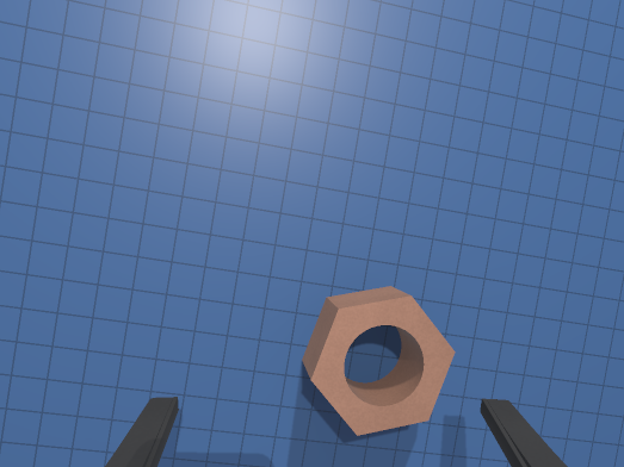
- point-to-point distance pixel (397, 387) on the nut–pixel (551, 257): 72 millimeters
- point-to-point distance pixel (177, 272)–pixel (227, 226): 21 millimeters
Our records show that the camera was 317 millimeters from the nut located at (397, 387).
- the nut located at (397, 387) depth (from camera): 317 millimeters
